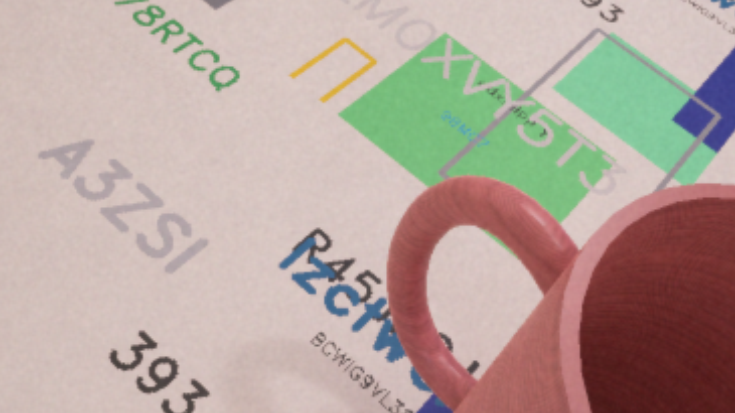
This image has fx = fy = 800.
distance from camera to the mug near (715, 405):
0.18 metres
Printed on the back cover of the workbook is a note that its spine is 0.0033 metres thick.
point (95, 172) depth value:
0.25 metres
